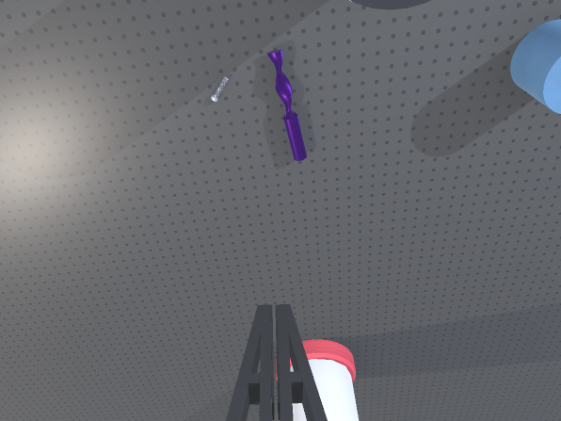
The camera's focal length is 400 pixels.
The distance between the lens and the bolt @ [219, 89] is 26.8 cm.
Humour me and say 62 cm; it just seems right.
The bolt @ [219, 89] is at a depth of 26.8 cm.
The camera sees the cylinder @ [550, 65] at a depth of 22.7 cm.
